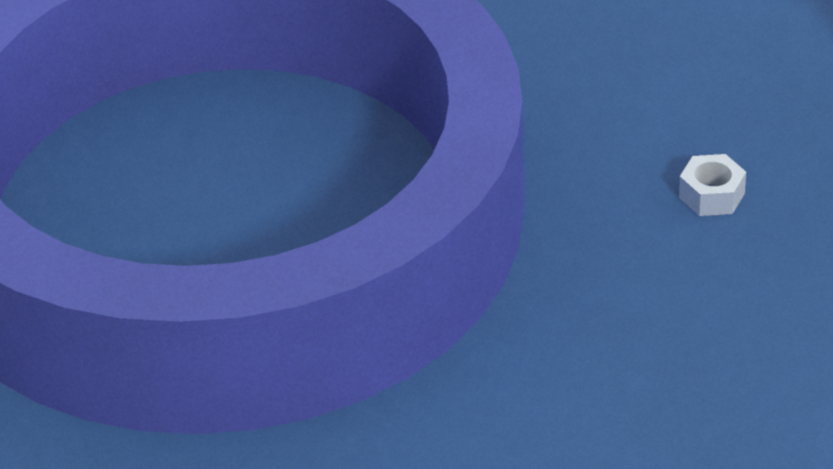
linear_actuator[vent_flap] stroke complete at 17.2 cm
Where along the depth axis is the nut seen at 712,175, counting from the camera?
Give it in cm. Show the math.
Physical size ≈ 1.1 cm
Opposite edges: (680, 185), (744, 185)
Apparent size = 744 − 680 = 64 px
Focal length ≈ 2520 px
Depth = focal length × physical size / apparent size = 2520 × 1.1 / 64 = 43.3 cm
